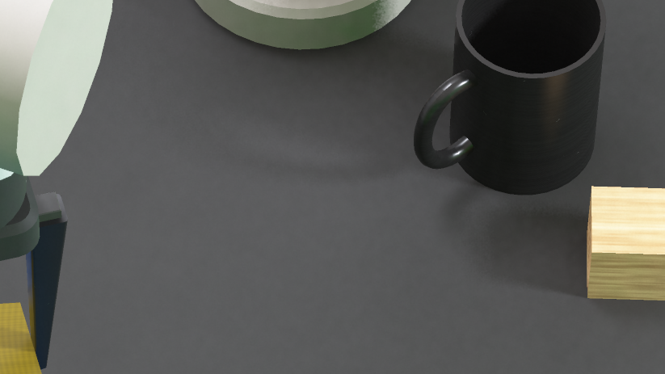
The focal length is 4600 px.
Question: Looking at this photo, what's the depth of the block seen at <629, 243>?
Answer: 7.9 feet.

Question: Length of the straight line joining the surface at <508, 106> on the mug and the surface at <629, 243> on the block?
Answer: 0.3 feet.

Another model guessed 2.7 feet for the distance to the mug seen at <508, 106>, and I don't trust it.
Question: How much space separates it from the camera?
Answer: 7.9 feet.

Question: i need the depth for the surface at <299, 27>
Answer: 8.2 feet.

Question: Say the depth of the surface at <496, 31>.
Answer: 8.1 feet.

